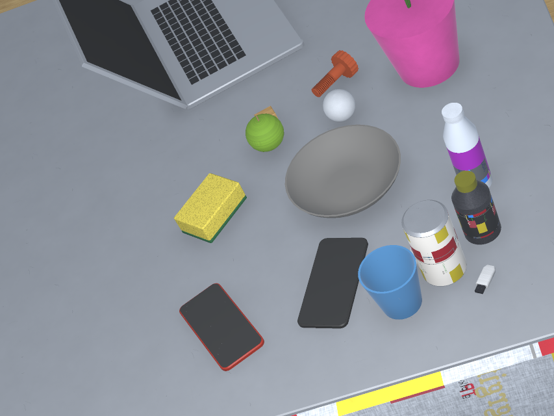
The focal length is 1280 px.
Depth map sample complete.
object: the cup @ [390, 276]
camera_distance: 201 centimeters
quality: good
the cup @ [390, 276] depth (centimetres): 201
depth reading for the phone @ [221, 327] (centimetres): 209
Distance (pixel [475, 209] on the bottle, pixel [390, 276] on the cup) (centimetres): 17
